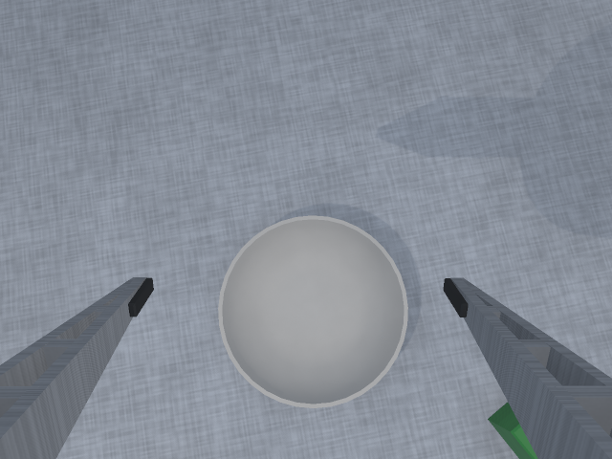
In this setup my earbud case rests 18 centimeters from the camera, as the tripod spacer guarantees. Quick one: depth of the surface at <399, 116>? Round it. 41 centimeters
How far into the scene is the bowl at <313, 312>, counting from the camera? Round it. 38 centimeters
